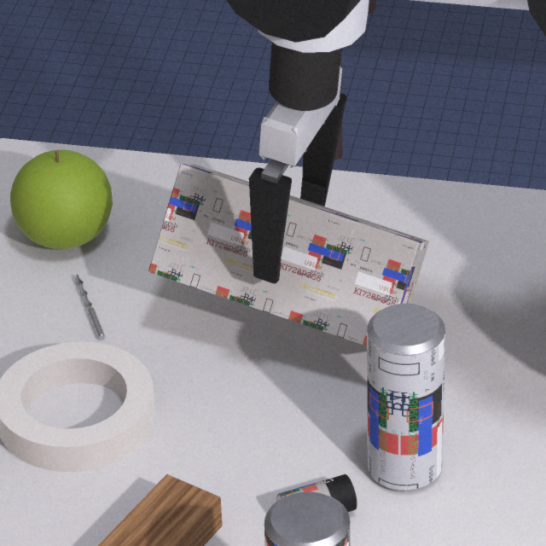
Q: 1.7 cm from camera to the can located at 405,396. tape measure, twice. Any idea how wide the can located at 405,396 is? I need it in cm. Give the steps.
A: 1.7 cm can't be right, so I'll go by the picture.
Distance ≈ 169.8 cm
Endpoints: (367, 397), (443, 397)
Apparent size = 443 - 367 = 76 px
Focal length ≈ 2480 px
True size = distance · apparent size / focal length = 169.8 · 76 / 2480 = 5.2 cm
